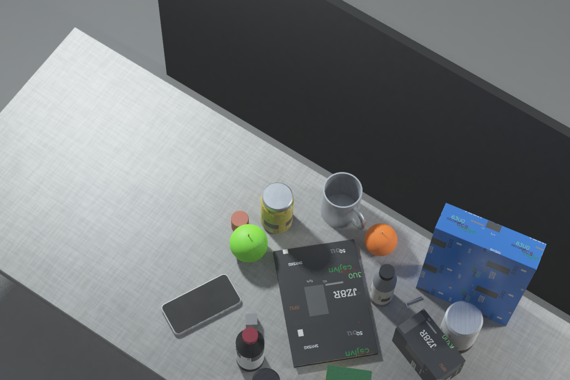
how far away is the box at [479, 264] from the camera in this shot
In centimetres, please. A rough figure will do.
about 236cm
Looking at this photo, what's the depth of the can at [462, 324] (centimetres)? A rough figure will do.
about 244cm
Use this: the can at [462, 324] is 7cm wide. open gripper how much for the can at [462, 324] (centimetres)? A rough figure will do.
7cm
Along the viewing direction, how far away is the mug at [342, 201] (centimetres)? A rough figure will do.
about 255cm
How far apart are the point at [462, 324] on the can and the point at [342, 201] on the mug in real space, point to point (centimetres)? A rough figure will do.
about 38cm
